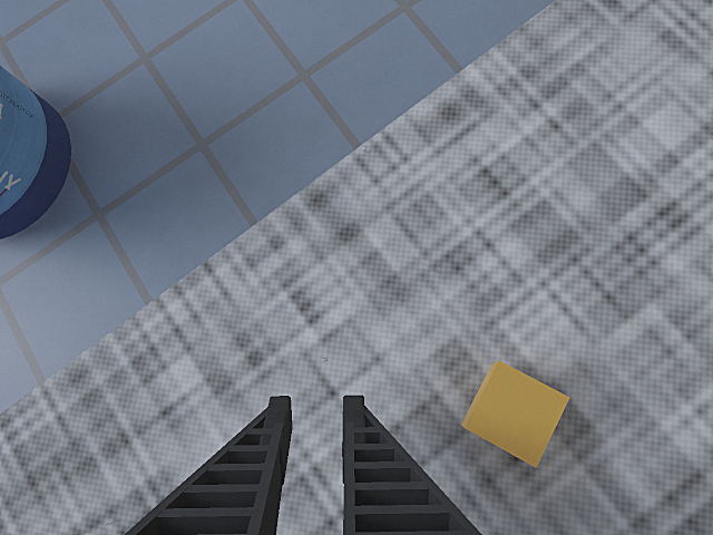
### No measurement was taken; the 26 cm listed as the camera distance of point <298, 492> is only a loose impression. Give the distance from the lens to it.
Roughly 18.8 cm.

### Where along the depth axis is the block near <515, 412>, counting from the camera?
Roughly 16.4 cm.

